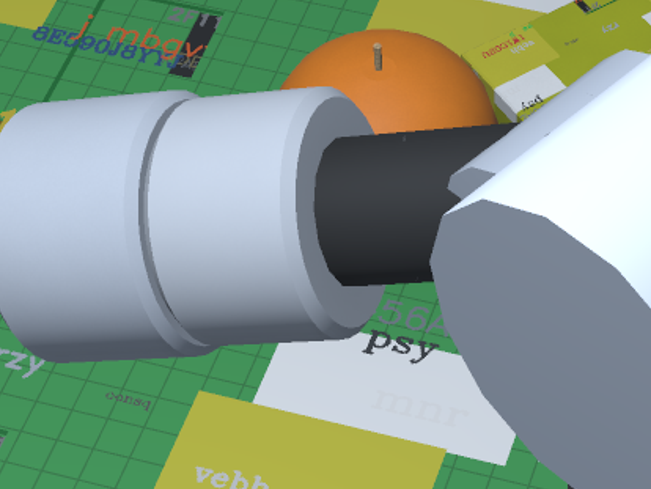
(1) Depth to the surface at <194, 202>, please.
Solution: roughly 0.618 m
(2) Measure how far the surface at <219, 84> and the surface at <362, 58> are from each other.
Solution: roughly 0.11 m
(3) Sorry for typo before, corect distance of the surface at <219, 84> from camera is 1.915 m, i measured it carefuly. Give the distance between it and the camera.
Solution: 1.915 m
